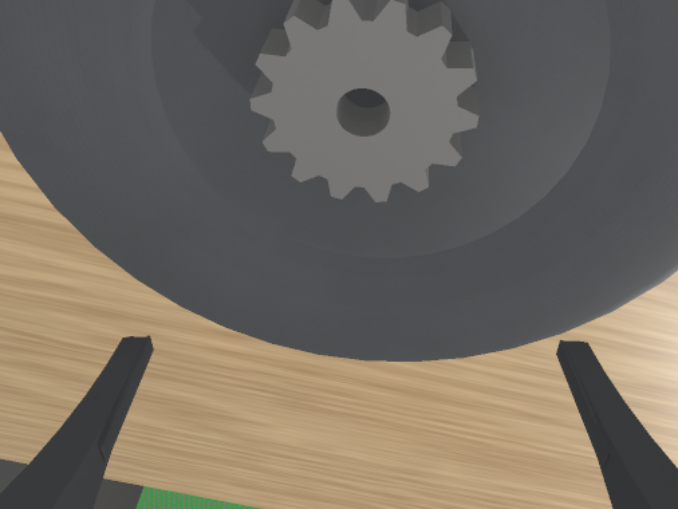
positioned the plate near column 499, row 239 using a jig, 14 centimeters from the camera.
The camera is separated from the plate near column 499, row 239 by 14 centimeters.
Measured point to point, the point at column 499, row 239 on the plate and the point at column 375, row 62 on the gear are 5.9 centimeters apart.
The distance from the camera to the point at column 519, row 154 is 12.4 centimeters.
